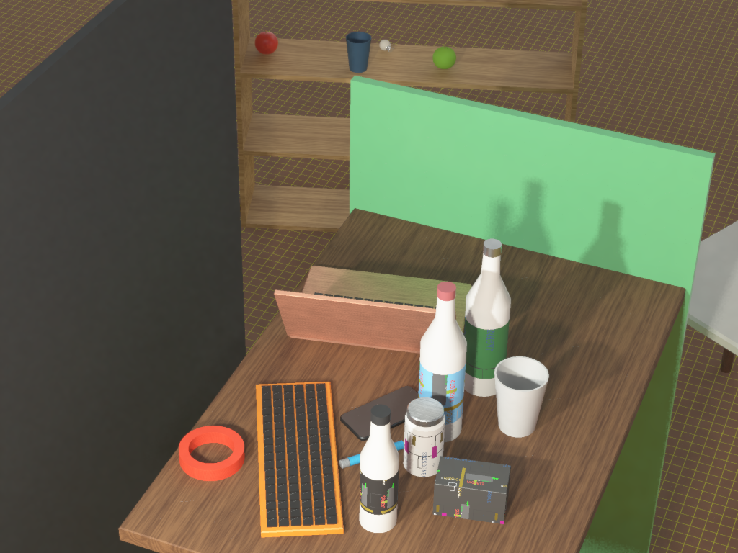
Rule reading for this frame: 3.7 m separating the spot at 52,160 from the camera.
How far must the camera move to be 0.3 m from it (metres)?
Going by the figure you gave, it's 3.4 m.
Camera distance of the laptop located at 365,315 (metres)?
It's 3.92 m away.
